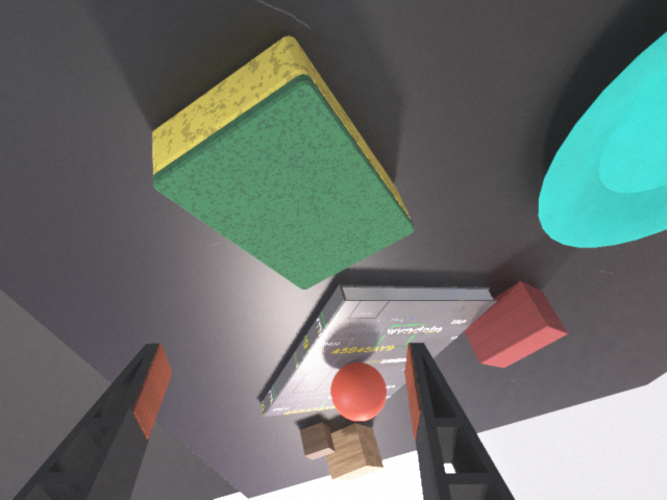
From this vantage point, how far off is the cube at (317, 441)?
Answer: 22 inches
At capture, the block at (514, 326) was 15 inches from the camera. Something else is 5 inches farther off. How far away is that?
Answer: 20 inches
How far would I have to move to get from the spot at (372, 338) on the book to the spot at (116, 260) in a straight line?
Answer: 8.2 inches
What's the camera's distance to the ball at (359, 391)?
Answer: 14.5 inches
